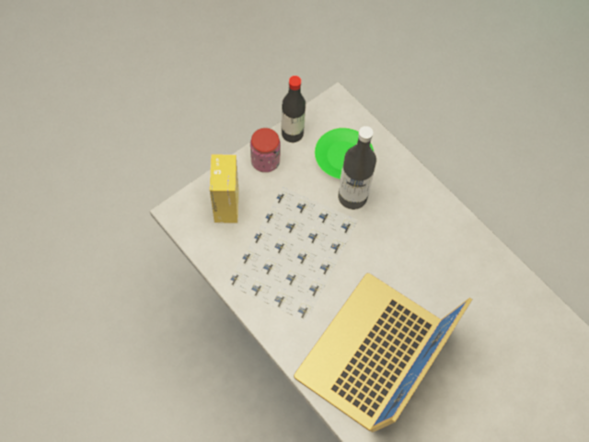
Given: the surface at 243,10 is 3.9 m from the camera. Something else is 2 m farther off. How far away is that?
5.9 m
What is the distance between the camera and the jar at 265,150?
2.35 m
